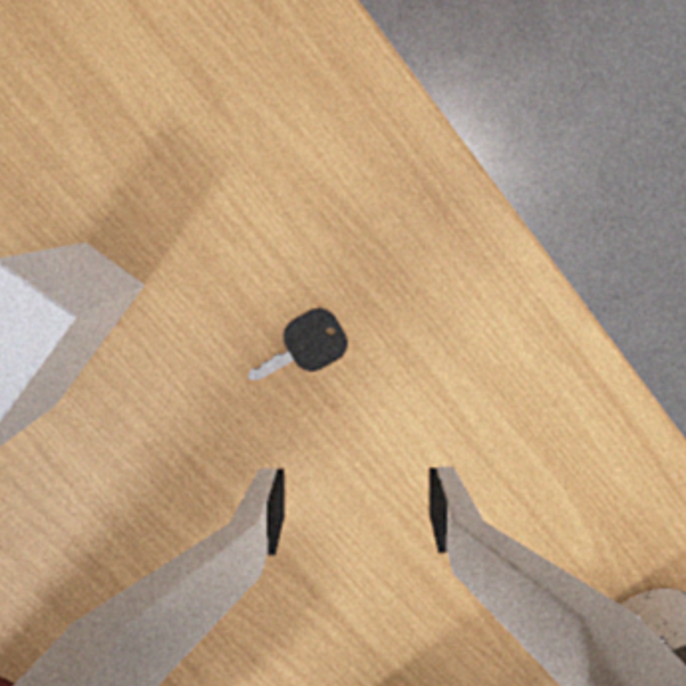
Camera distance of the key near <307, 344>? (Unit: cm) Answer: 25.7
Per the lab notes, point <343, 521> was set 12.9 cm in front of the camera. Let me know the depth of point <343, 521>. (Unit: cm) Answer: 12.9
